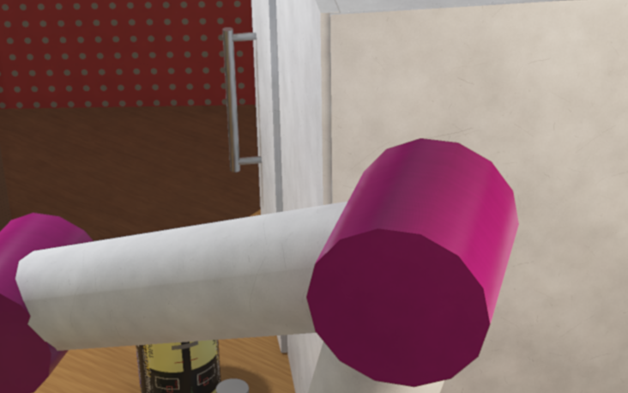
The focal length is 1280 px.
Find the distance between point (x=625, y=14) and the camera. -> Roughly 36.8 inches.
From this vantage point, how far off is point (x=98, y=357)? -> Roughly 56.4 inches.
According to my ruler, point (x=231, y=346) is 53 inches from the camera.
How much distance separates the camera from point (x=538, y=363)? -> Roughly 39.4 inches.
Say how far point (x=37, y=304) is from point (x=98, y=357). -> Roughly 19.7 inches.
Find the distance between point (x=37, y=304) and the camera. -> Roughly 33.2 inches.
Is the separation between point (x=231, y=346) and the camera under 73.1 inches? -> Yes.
